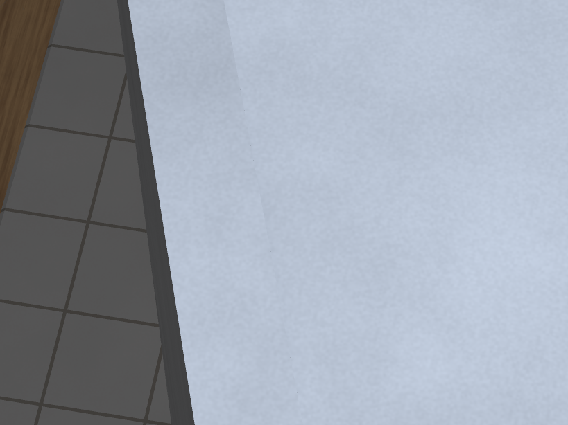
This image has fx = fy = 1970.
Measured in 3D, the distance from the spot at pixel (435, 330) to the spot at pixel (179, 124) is 5.7 cm.
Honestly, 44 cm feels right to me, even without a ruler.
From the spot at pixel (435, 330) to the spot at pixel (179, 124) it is 5.7 cm.
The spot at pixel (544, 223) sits 32.2 cm from the camera.
